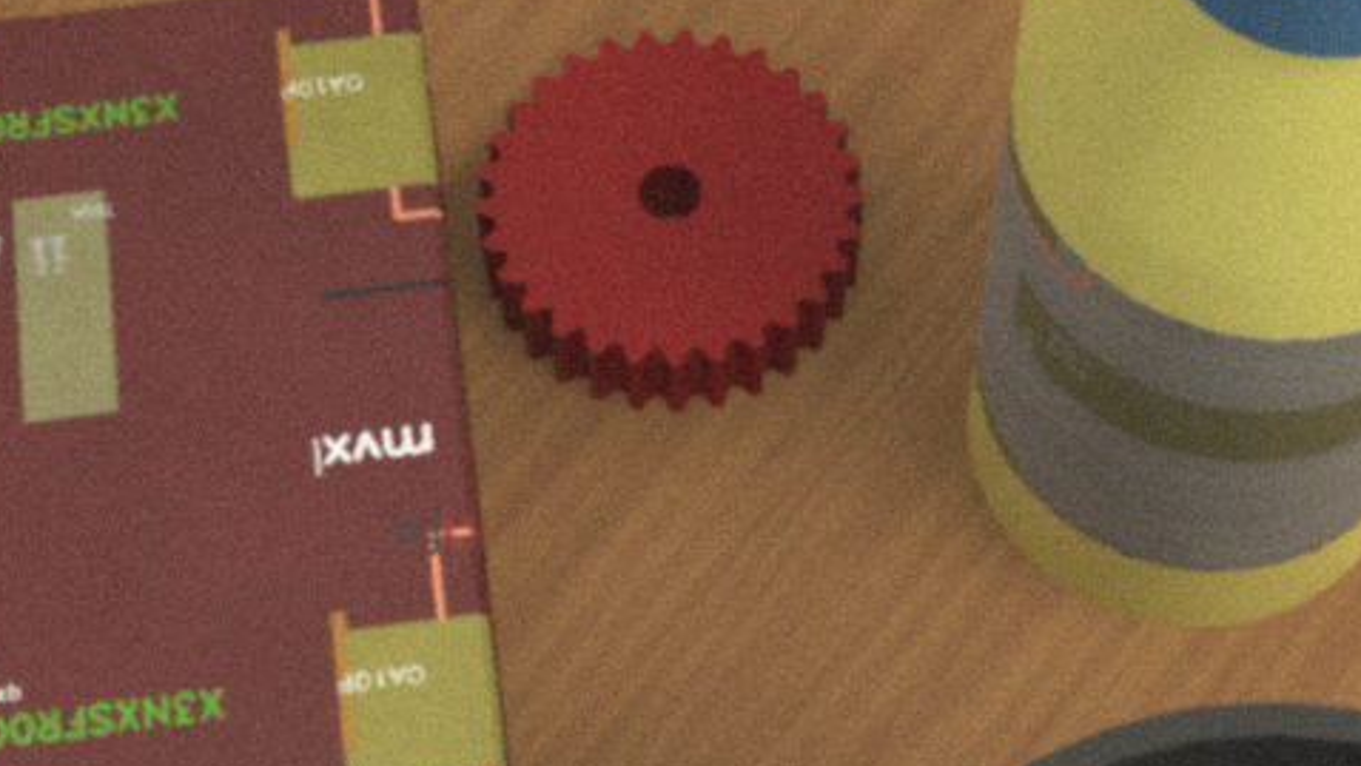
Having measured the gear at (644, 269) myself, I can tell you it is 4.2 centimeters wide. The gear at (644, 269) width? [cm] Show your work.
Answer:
Actual size = 4.2 cm, as given
No estimate is needed, so the answer is 4.2 cm.
